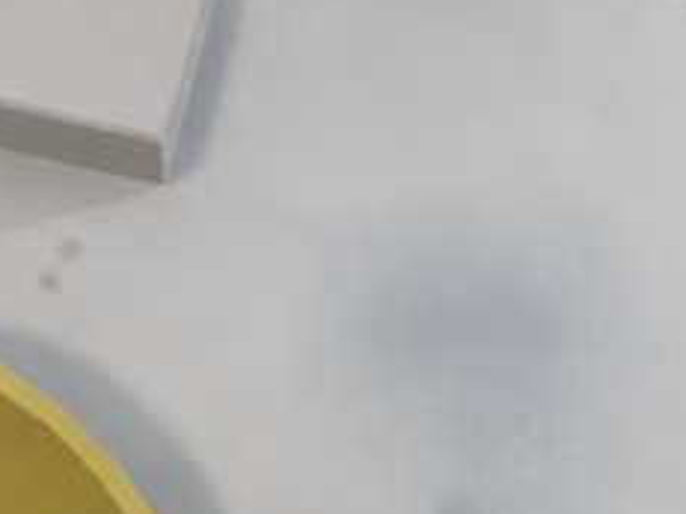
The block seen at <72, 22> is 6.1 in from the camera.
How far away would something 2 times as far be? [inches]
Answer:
12.2 in
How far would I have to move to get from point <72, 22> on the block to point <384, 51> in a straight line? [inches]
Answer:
about 3 in
